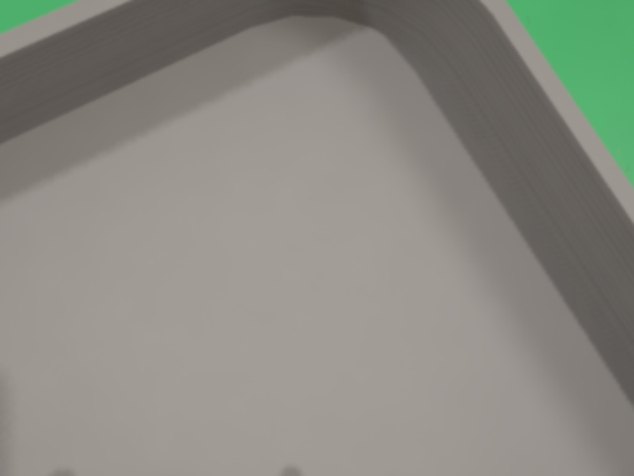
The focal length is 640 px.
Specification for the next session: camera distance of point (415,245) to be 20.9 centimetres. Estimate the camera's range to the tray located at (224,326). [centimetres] 20.2
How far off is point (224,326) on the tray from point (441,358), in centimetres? 7.3
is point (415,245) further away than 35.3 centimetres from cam No.
